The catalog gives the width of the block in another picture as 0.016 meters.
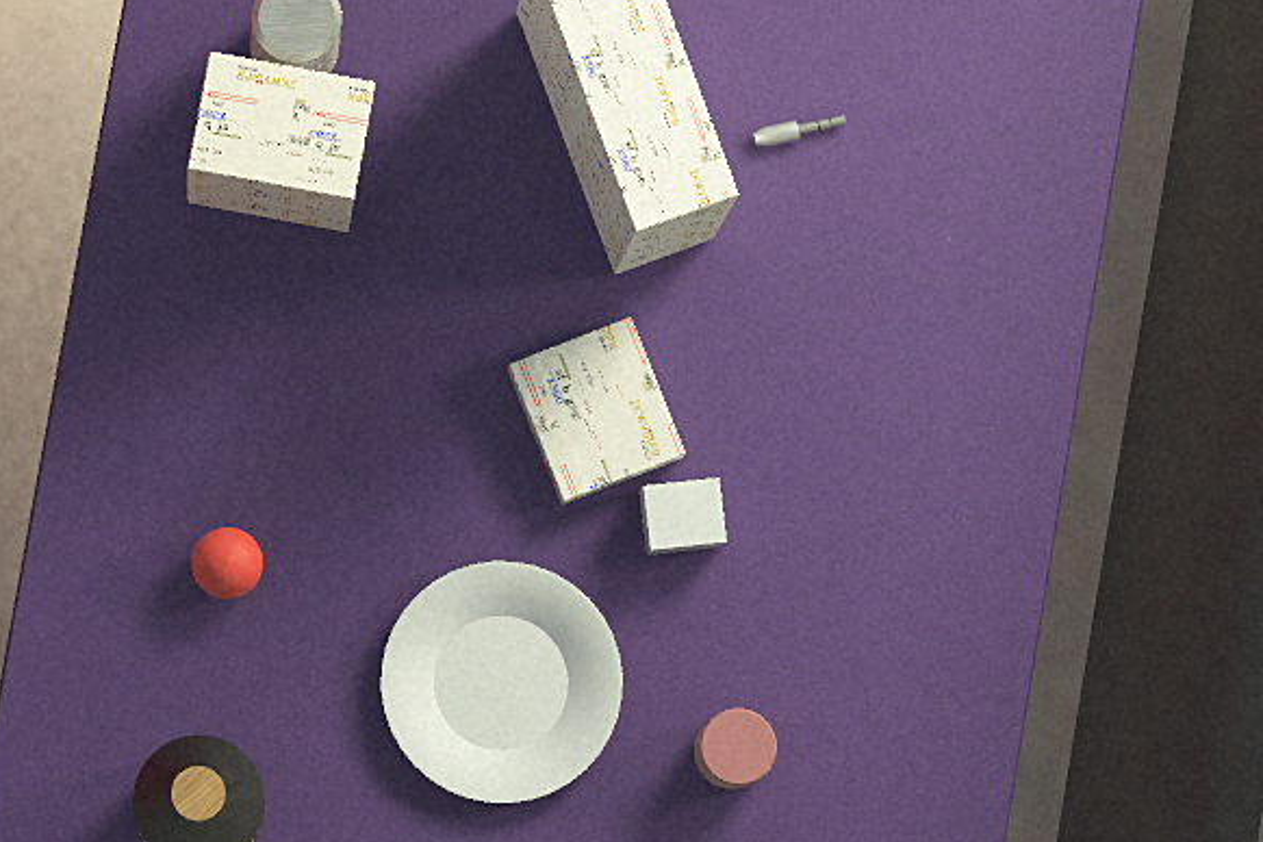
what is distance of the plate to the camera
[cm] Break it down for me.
Physical size ≈ 14.3 cm
Edge pixels: (383, 682), (621, 682)
Apparent size = 621 - 383 = 238 px
Focal length ≈ 7190 px
Depth = focal length * physical size / apparent size = 7190 * 14.3 / 238 = 432.0 cm
